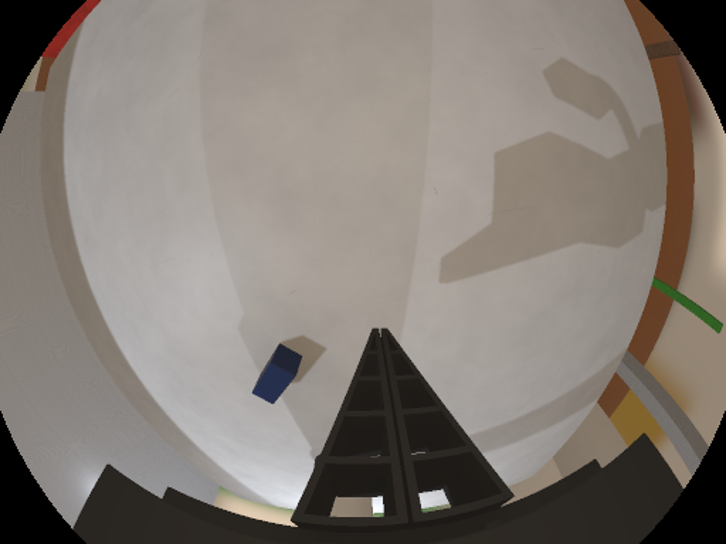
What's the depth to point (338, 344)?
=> 18.2 cm
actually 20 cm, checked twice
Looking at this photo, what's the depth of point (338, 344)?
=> 20 cm
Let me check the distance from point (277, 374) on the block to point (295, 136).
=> 18.2 cm
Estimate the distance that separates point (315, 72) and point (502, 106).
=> 13.4 cm
